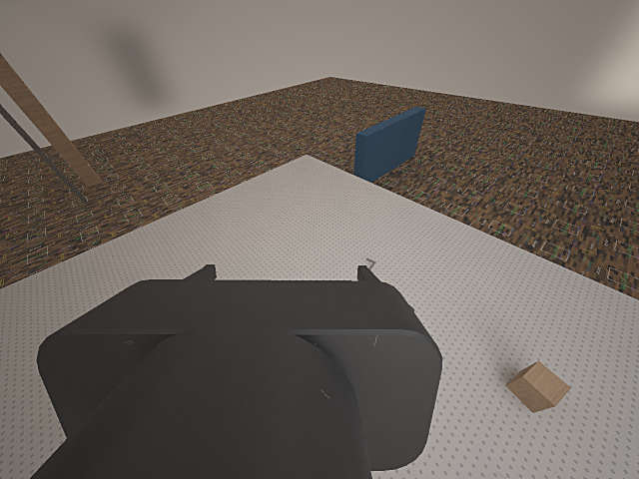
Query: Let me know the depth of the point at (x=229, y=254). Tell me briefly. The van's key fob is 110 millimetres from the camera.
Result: 522 millimetres, roughly.
